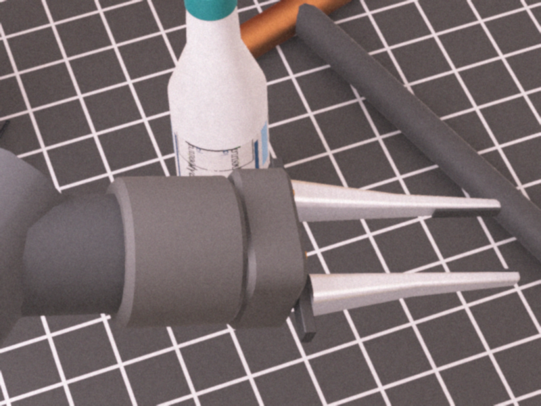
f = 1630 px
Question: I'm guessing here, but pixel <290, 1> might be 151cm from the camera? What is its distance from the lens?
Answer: 118cm.

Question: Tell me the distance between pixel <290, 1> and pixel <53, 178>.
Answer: 22cm.

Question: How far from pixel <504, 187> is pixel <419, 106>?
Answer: 9cm.

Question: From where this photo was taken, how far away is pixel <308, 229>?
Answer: 109cm.

